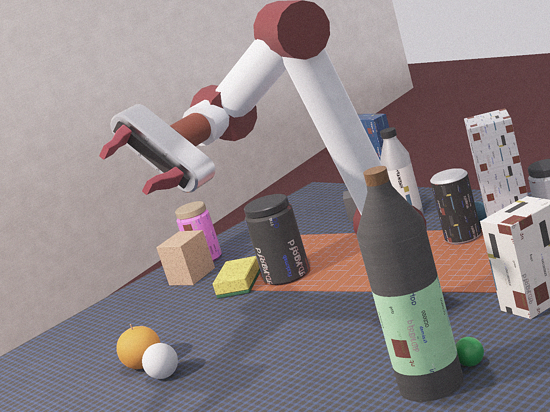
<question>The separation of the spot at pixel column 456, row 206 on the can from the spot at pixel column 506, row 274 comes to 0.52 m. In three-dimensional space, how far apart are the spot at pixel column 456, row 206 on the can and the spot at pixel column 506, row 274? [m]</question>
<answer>0.52 m.</answer>
